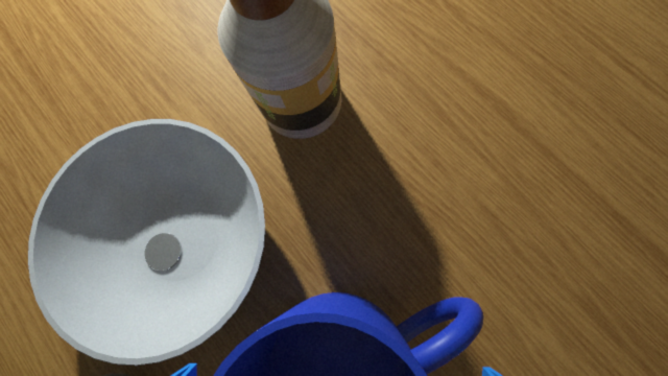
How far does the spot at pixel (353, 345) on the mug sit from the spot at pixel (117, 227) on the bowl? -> 170 millimetres.
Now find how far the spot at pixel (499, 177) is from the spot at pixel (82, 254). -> 267 millimetres.
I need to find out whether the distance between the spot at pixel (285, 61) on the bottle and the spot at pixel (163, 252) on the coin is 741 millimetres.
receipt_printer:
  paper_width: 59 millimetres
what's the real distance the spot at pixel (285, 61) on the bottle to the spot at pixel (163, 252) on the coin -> 149 millimetres.
